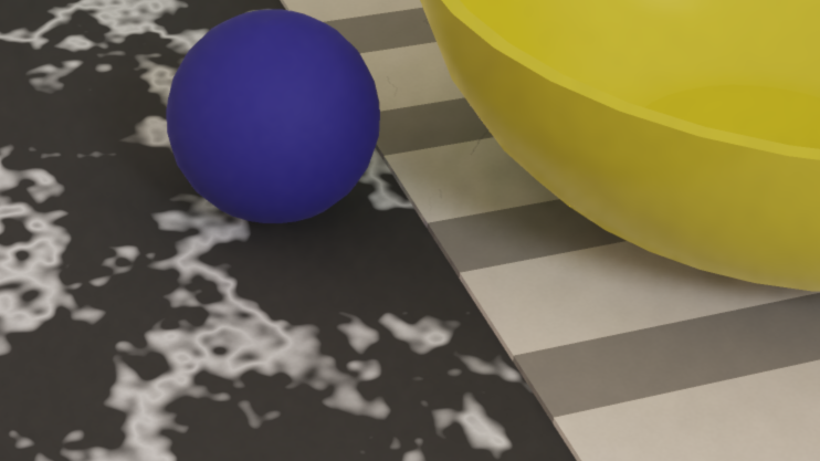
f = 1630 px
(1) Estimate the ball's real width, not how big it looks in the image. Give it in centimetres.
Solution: 3.8
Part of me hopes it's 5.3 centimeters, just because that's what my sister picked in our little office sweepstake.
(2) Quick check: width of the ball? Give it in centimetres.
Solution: 3.8
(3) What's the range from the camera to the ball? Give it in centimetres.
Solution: 28.4
